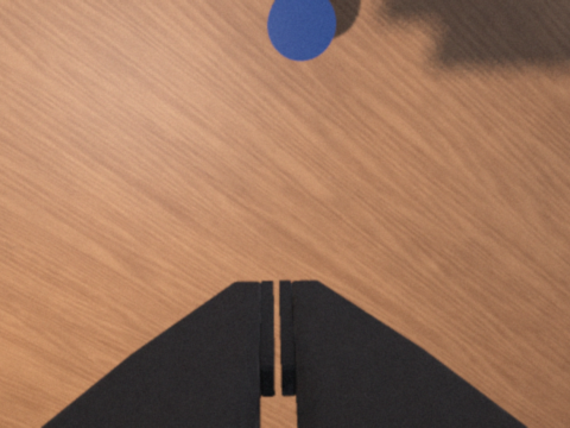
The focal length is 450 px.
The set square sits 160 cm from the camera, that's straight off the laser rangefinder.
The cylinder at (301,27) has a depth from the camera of 20.4 cm.
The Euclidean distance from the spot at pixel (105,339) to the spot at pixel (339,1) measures 27.5 cm.
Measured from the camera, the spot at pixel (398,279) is 30.6 cm away.
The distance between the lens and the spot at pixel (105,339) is 32.9 cm.
